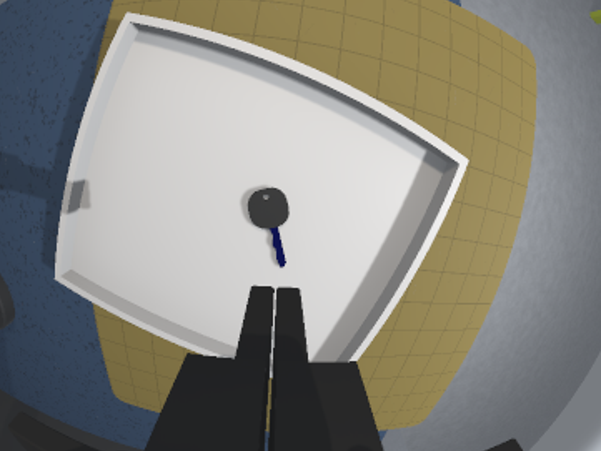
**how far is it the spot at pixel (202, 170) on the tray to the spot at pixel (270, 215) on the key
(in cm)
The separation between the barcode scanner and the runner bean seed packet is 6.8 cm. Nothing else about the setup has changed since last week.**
About 5.5 cm

